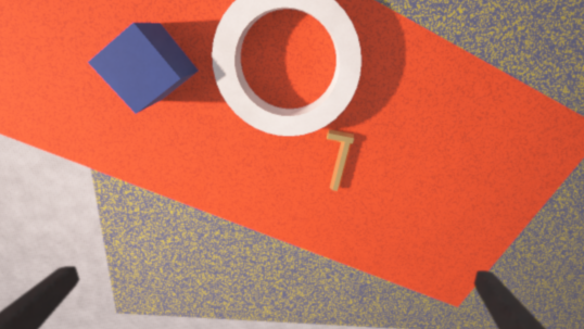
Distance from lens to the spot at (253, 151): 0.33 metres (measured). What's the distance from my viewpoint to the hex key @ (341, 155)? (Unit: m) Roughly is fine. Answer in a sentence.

The depth is 0.32 metres.

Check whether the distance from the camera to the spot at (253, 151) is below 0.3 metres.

no

